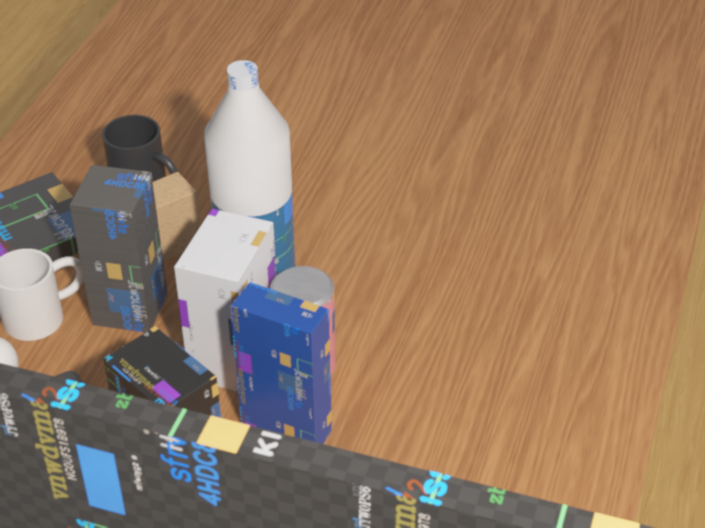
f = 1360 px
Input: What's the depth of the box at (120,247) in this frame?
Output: The box at (120,247) sits about 4.7 ft away.
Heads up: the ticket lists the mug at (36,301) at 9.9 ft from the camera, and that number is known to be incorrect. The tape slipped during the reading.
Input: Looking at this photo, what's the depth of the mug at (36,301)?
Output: 4.9 ft or so.
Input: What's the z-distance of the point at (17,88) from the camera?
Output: 11.2 ft from the camera.
